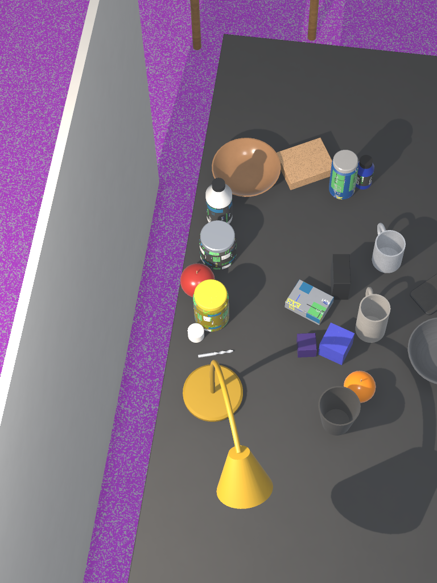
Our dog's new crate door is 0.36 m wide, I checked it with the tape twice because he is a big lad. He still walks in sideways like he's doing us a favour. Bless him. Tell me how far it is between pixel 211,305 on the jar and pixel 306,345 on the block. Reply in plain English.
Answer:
roughly 0.23 m
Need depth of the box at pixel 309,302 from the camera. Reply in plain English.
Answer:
2.76 m, roughly.
